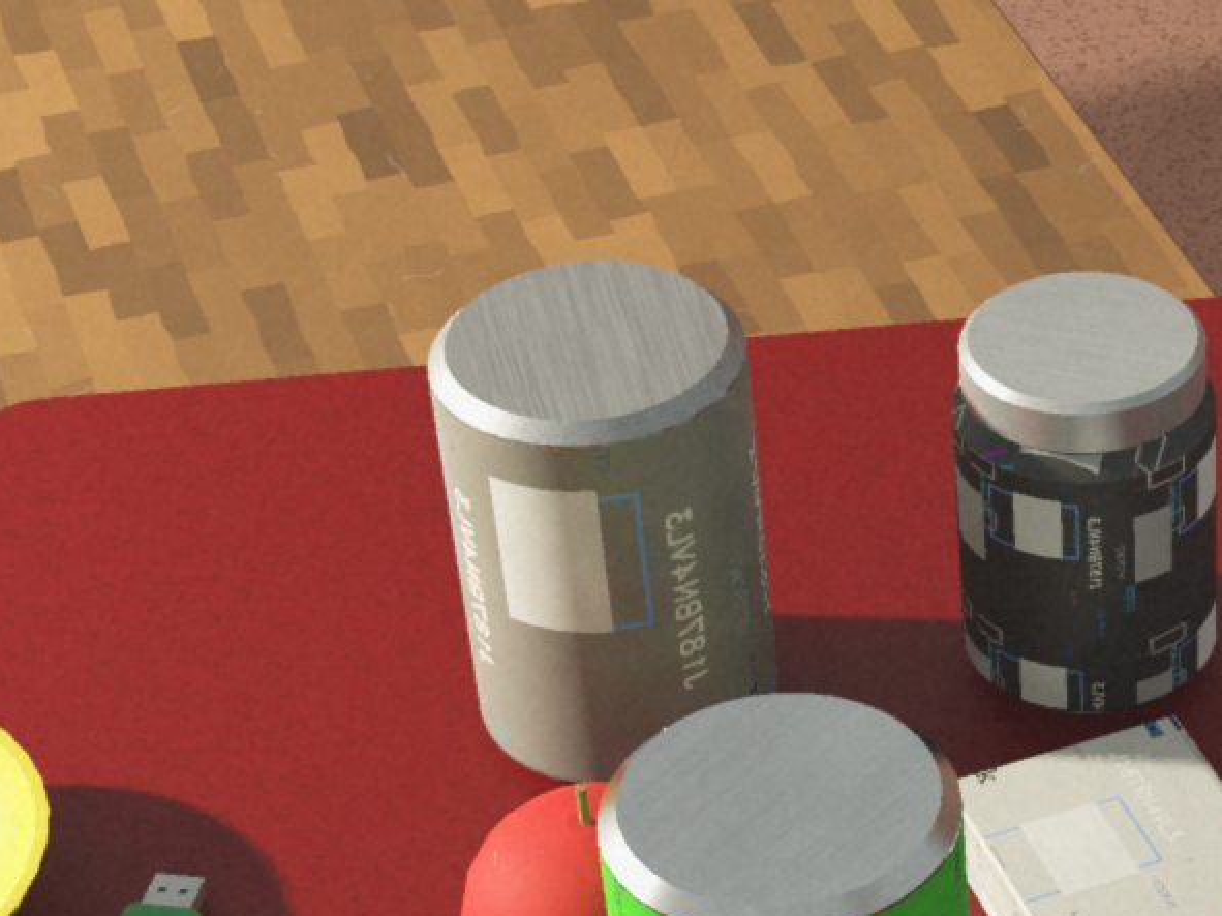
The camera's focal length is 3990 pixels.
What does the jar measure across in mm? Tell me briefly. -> Approximately 63 mm.
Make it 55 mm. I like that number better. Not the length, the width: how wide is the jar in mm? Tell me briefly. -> Around 63 mm across.
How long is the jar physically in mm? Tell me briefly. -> Estimated 108 mm.
